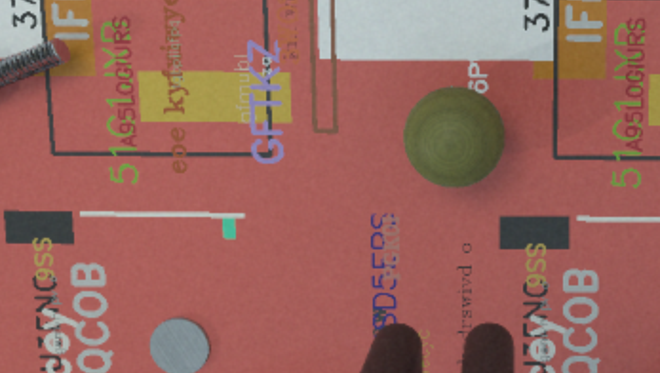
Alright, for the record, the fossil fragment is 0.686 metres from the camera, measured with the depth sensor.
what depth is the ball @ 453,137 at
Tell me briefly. The camera sees the ball @ 453,137 at a depth of 0.244 metres.
